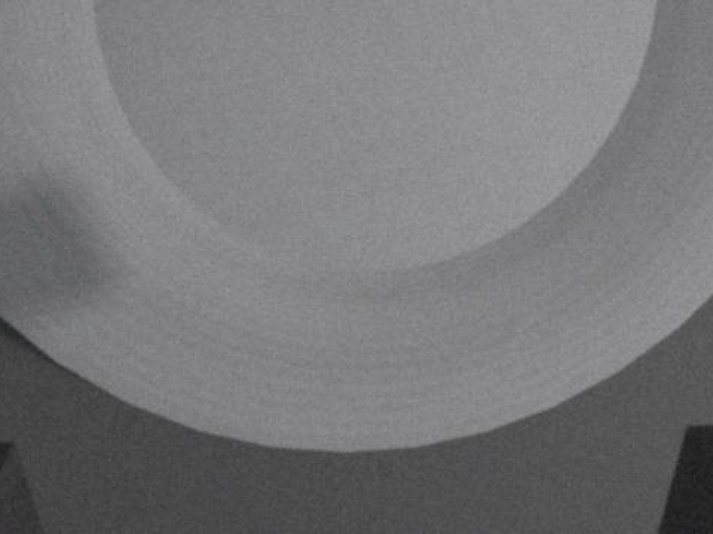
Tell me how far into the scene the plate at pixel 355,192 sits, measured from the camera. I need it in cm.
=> 19
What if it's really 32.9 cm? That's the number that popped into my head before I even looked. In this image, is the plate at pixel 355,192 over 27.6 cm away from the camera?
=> No.
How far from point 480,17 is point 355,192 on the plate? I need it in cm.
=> 4.7
